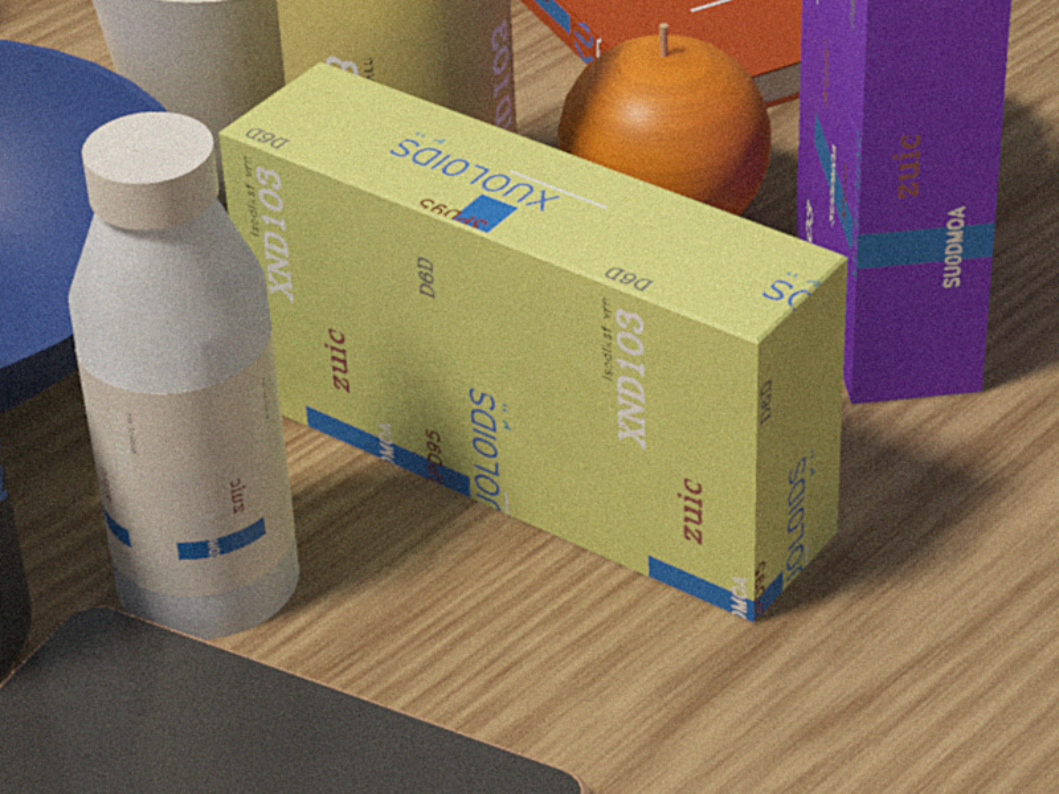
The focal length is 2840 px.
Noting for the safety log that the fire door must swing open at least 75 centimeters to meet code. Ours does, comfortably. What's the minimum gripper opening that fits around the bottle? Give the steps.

Distance ≈ 68.7 cm
Edges: (82, 387), (274, 363)
Apparent span = √((274 − 82)² + (387 − 363)²) = 193 px
Actual span = distance × apparent span / focal length = 68.7 × 193 / 2840 = 4.7 cm
